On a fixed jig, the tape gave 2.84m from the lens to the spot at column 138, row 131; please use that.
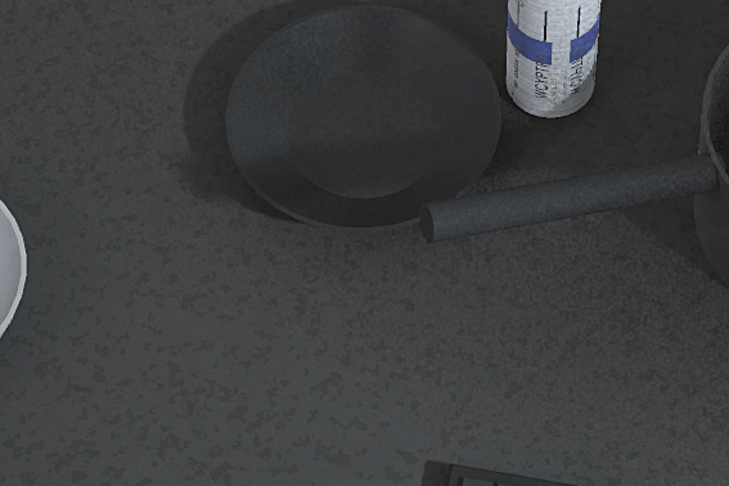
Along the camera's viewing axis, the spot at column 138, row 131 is 2.84m out.
